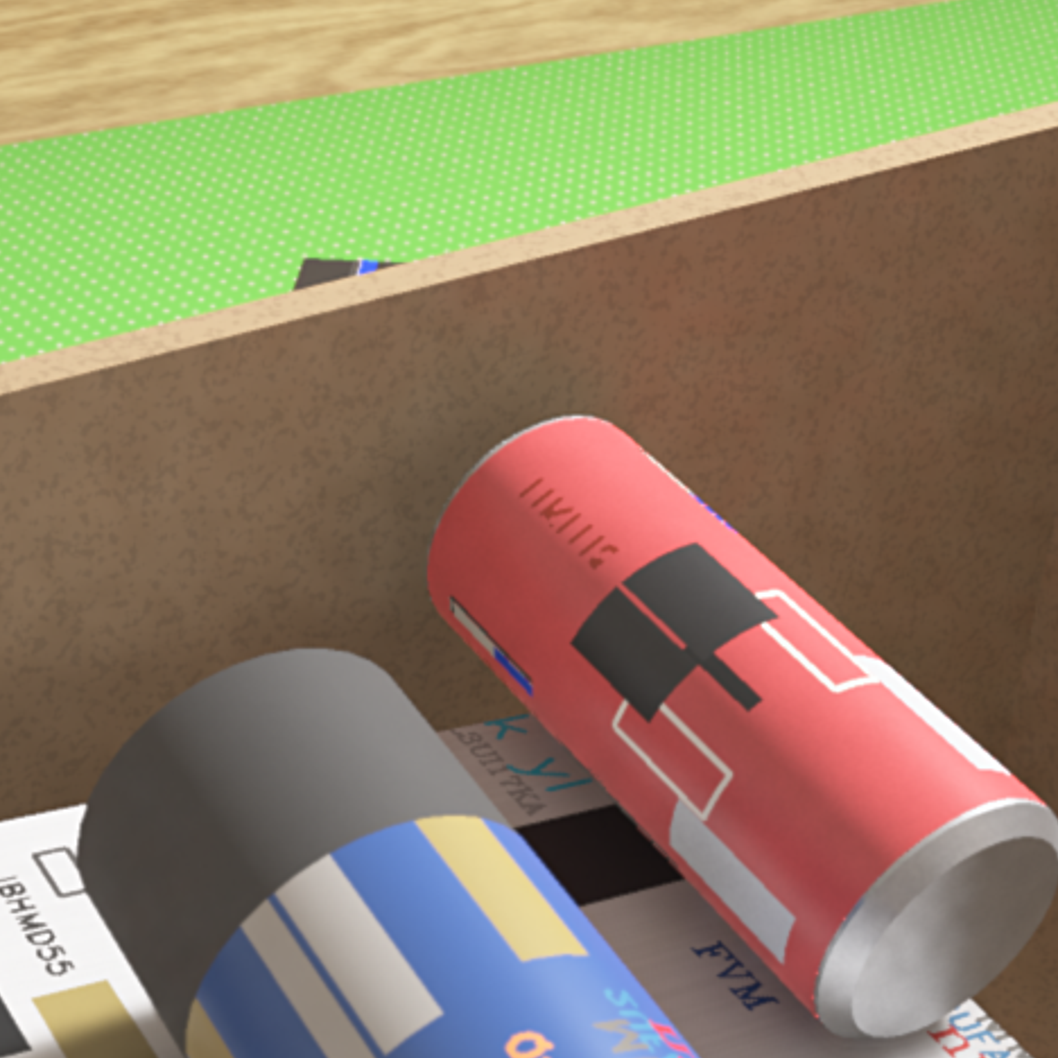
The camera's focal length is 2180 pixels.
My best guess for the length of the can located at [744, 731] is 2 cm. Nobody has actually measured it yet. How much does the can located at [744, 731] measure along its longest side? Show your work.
Depth ≈ 40.7 cm
Opposite edges: (479, 460), (994, 975)
Apparent size = √((994 - 479)² + (975 - 460)²) = 728 px
Actual size = depth · apparent size / focal length = 40.7 · 728 / 2180 = 13.6 cm
